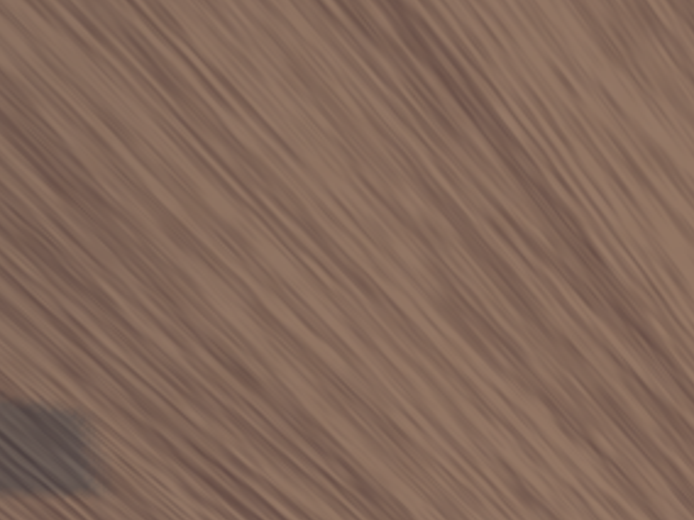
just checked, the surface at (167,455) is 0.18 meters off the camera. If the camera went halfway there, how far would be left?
0.09 meters
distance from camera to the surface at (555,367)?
About 0.17 meters
